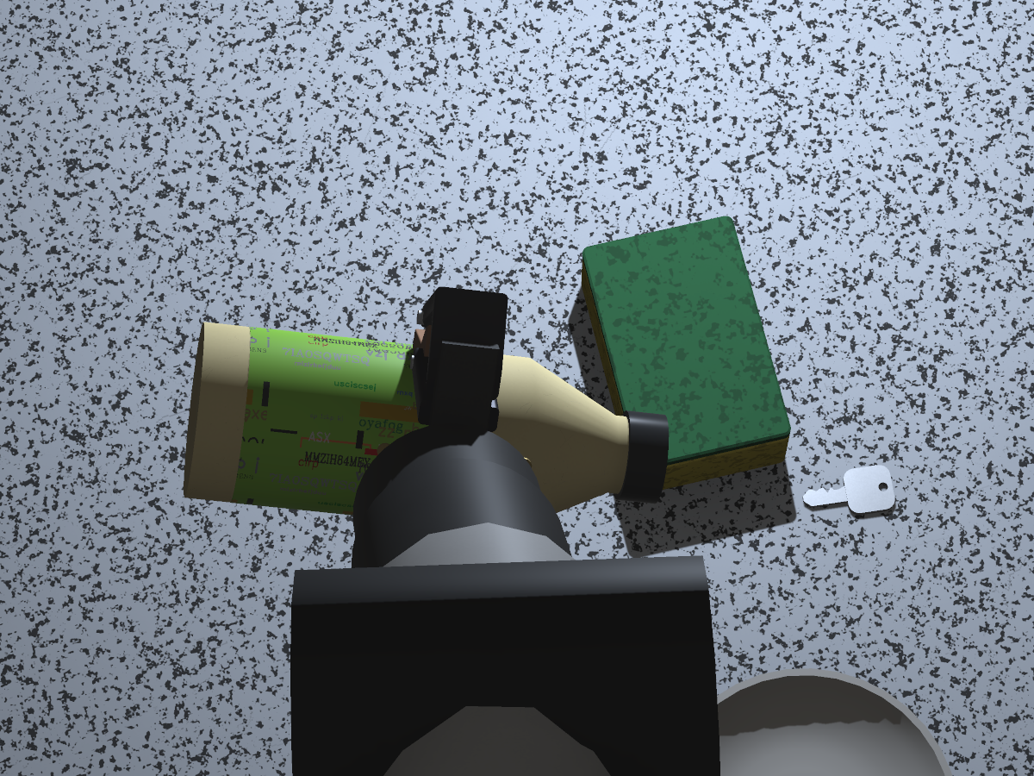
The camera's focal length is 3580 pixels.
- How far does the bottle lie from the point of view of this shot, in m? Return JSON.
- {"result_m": 1.157}
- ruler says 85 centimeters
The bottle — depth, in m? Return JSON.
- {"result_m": 0.85}
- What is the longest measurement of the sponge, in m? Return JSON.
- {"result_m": 0.08}
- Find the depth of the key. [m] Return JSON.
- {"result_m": 1.131}
